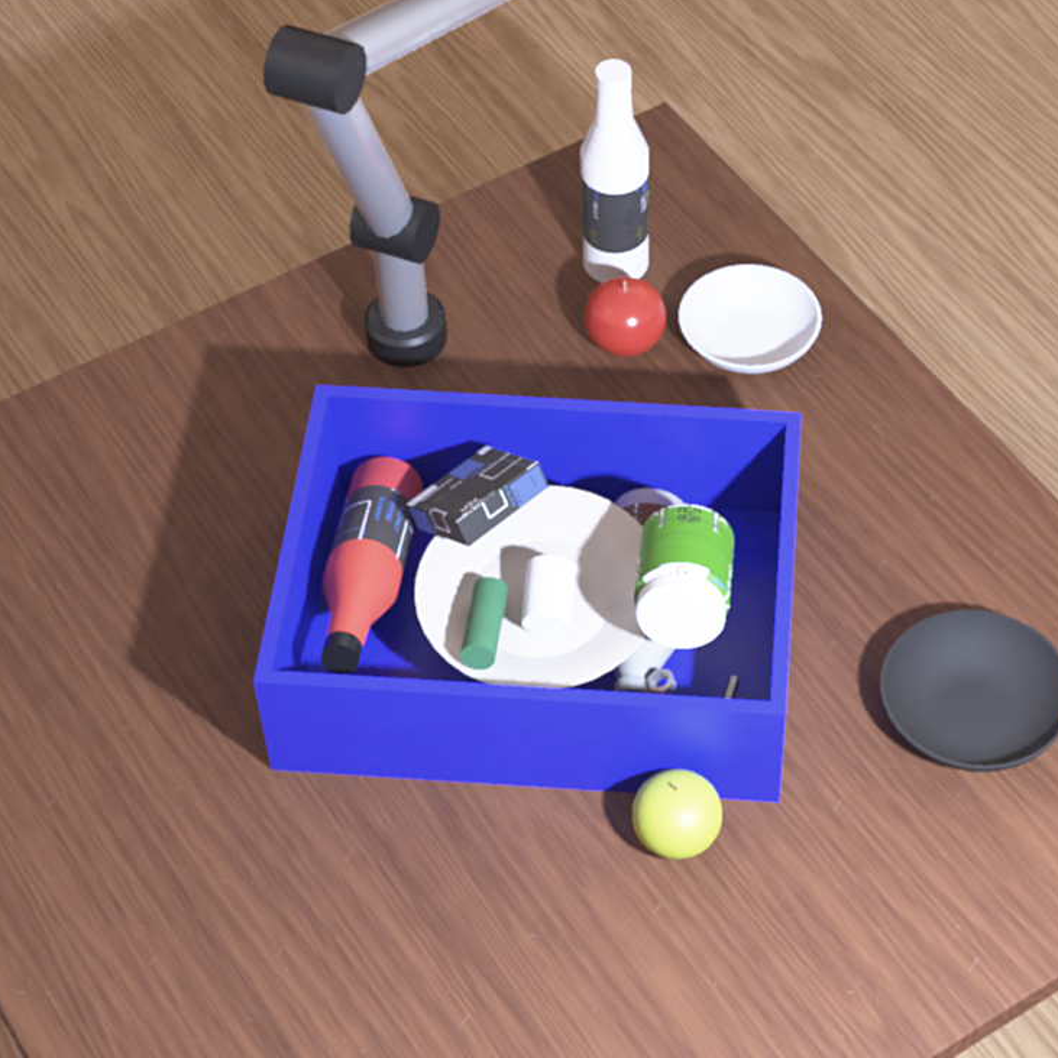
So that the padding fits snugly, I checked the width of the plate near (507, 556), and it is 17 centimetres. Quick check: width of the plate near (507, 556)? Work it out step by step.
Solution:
Physical size = 17.0 cm (from the question)
No estimate is needed, so the answer is 17.0 cm.
